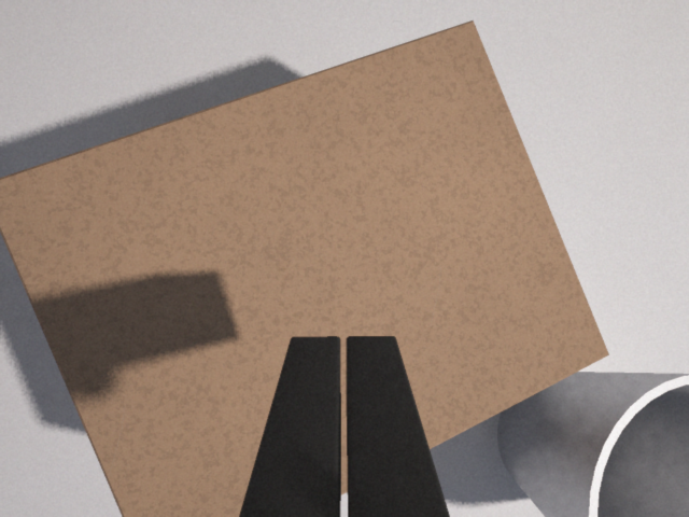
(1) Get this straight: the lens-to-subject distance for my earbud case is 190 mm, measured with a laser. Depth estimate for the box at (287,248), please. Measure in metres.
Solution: about 0.131 meters
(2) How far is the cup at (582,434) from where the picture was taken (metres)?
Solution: about 0.173 meters
